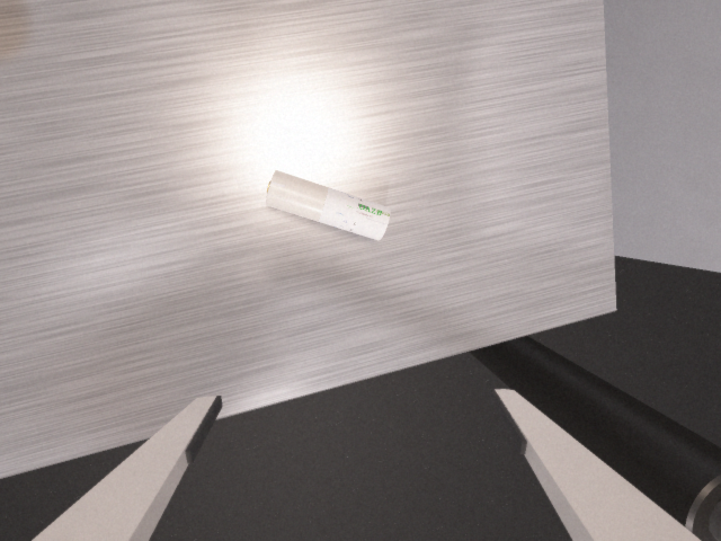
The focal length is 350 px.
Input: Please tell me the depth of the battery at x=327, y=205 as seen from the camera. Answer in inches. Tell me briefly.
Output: Maybe 7.7 in.
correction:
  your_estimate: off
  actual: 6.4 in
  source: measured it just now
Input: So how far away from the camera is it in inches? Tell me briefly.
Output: You said it's 6.4 in.
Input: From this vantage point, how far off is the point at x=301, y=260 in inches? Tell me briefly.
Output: That's 7.2 in.
